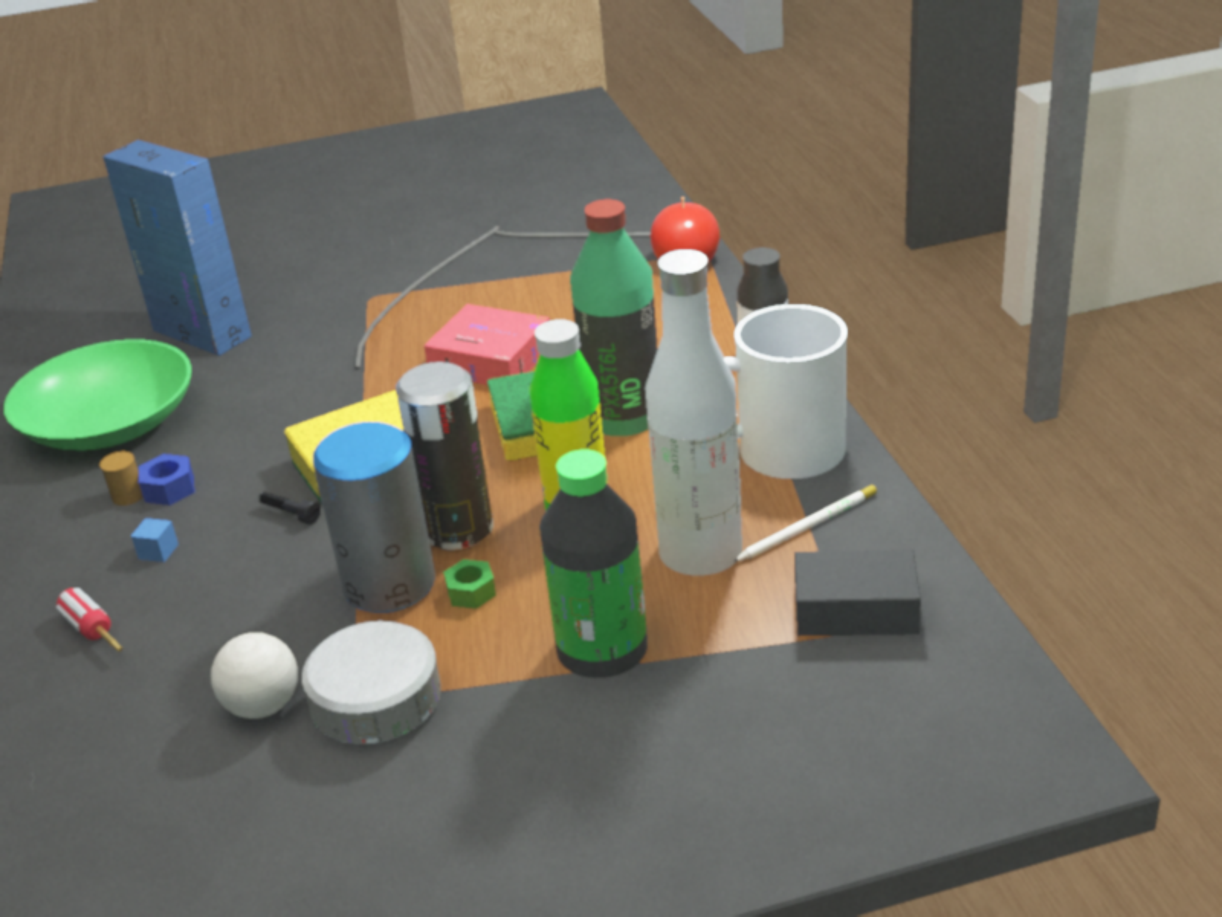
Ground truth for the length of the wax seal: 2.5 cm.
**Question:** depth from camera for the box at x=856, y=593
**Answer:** 99.7 cm.

